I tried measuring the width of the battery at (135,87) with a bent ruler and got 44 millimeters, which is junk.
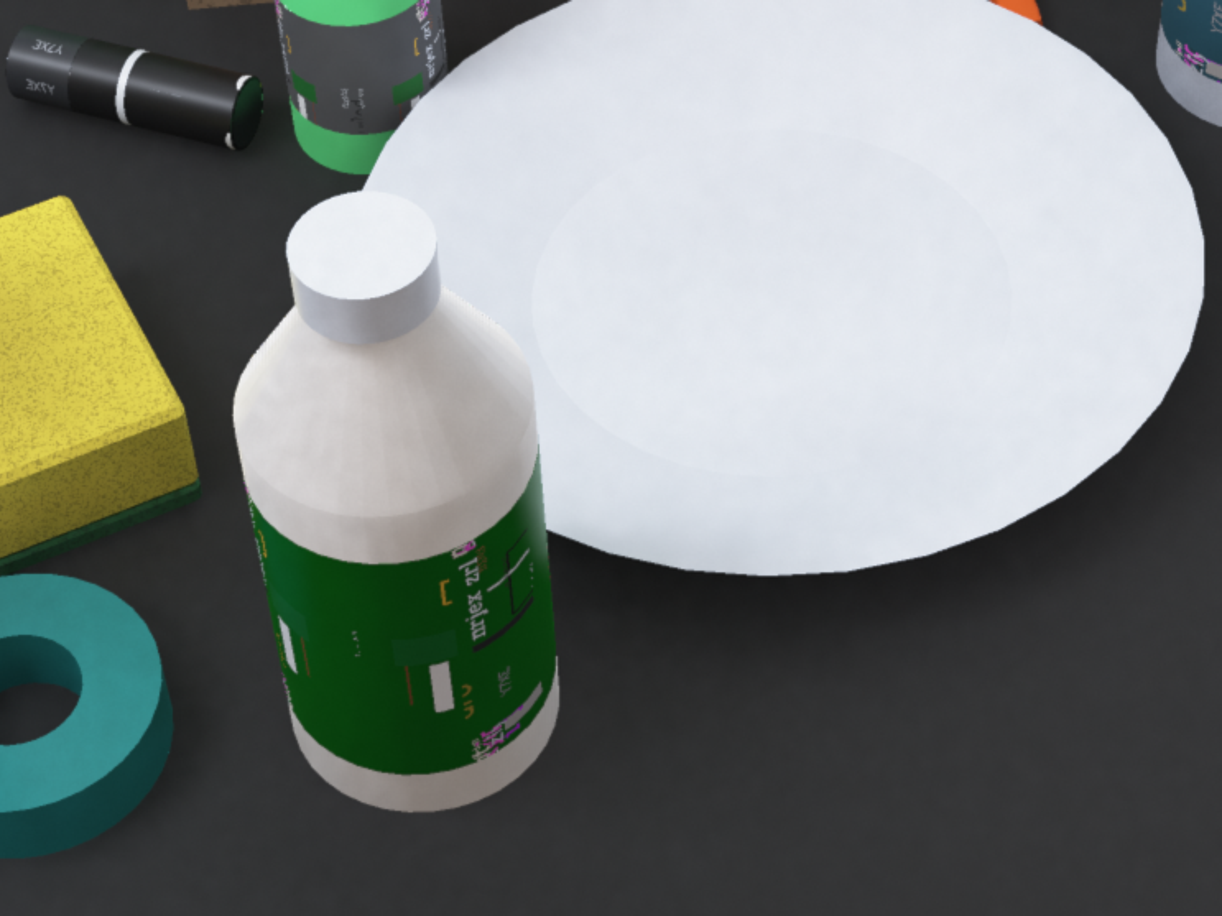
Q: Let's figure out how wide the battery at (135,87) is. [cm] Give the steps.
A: Depth: about 86.4 cm
Edge pixels: (126, 123), (142, 51)
Size in pixels = sqrt((142 - 126)^2 + (123 - 51)^2) = 74 px
Focal length: about 3140 px
Real size = depth * size in pixels / focal length = 86.4 * 74 / 3140 = 2.0 cm
